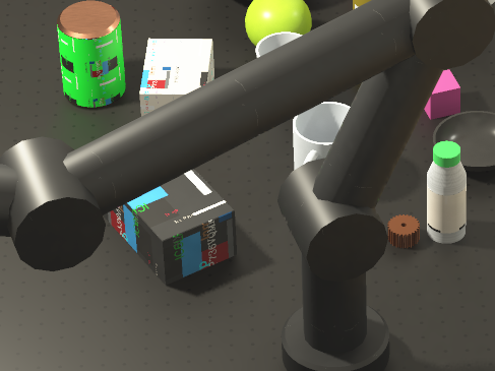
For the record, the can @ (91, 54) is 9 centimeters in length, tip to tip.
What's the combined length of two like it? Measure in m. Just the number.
0.18
